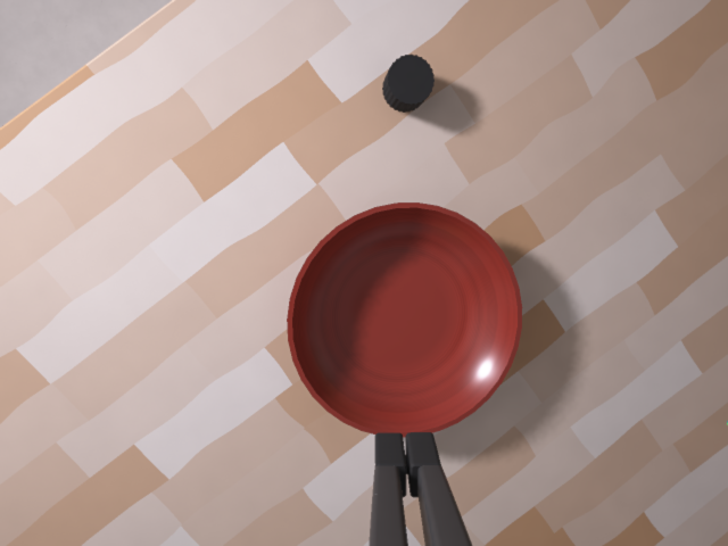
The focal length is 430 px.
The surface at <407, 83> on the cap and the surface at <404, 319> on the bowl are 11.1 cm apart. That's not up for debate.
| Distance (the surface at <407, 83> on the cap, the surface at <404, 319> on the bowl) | 11.1 cm. |
